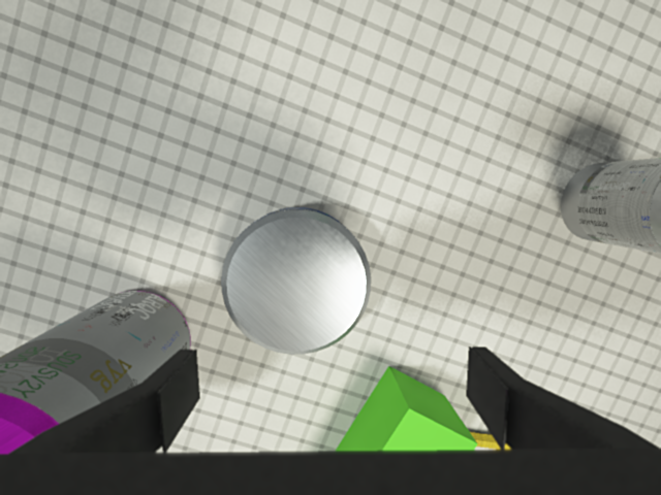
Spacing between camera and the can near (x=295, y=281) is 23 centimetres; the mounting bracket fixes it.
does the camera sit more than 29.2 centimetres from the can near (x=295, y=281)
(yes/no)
no
